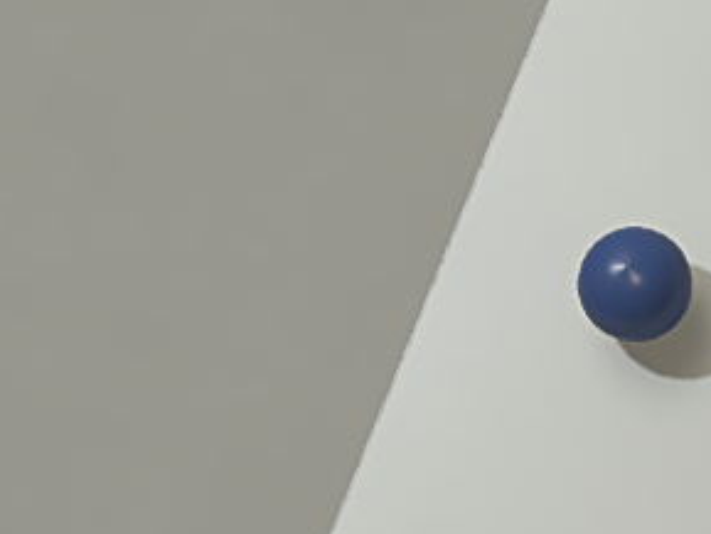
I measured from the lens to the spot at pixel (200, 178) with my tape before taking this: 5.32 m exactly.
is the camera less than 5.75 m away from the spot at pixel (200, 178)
yes
